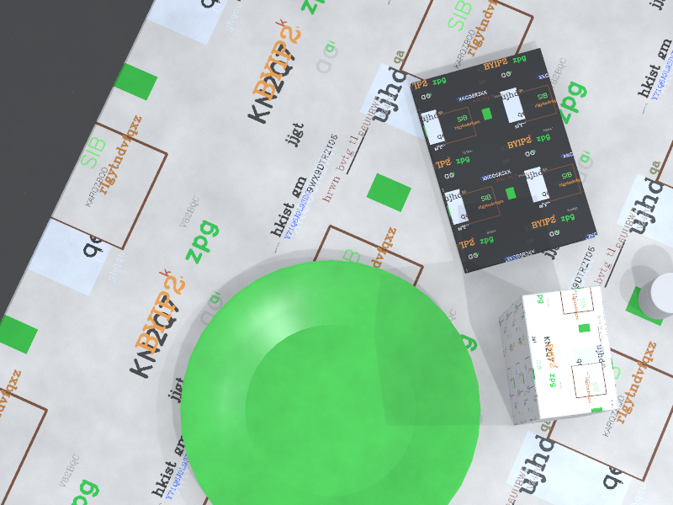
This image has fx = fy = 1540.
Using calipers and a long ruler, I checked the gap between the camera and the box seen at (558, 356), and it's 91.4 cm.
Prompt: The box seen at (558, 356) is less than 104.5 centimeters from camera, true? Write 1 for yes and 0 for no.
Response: 1

